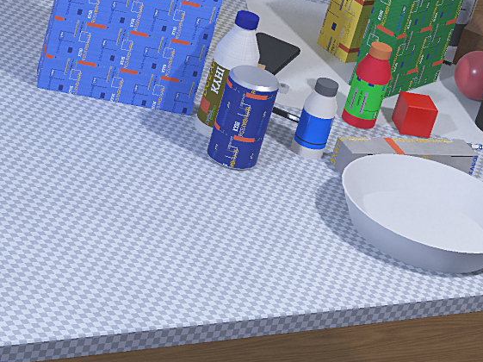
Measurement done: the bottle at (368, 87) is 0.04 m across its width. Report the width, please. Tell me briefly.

0.04 m wide.

